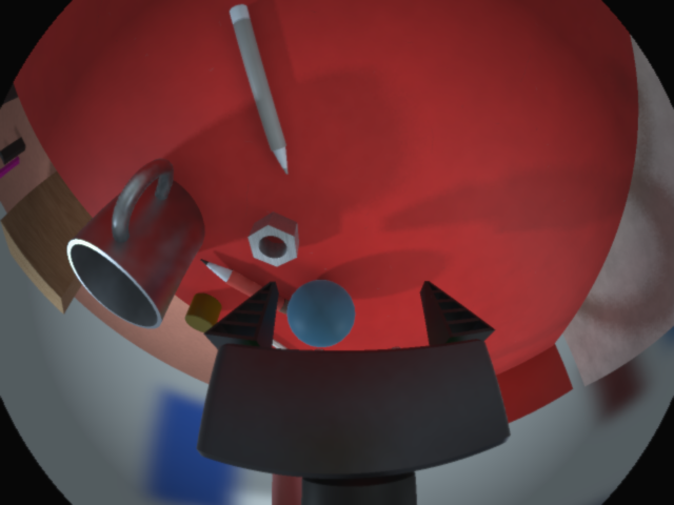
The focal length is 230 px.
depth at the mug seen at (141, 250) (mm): 91
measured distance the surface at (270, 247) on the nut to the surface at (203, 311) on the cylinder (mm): 111
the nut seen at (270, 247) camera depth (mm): 164
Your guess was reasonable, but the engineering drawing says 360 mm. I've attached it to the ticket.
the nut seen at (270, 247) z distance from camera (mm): 360
